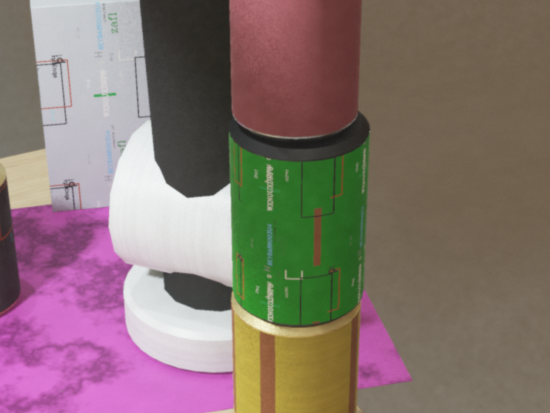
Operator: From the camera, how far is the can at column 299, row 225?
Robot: 64.4 cm
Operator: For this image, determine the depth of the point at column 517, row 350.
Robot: 202.7 cm
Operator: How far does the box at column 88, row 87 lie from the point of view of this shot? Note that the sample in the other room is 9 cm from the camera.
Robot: 101.8 cm
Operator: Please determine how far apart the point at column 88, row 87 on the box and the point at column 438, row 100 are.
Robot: 188.8 cm
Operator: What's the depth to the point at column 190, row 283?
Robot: 87.7 cm
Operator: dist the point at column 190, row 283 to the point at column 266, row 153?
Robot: 26.7 cm
